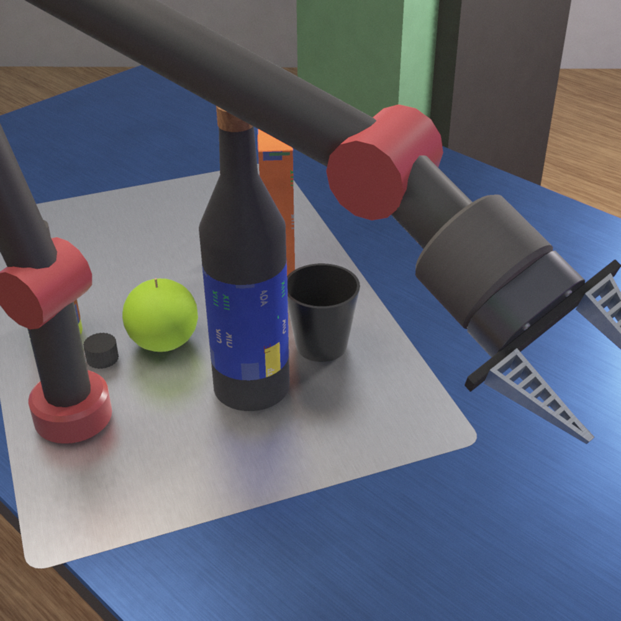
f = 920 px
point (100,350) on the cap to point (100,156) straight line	46.2 cm
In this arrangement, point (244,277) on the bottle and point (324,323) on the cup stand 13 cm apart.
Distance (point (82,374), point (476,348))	37.8 cm
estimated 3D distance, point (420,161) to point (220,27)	260.7 cm
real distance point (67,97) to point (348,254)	58.4 cm
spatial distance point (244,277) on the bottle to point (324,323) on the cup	13 cm
